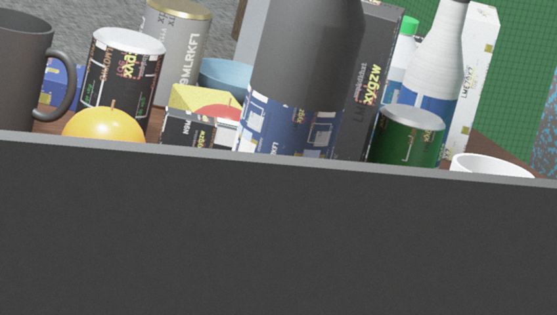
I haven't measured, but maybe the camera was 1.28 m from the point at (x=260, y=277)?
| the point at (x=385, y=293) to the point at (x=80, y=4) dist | 4.14 m |
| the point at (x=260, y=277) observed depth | 1.55 m |
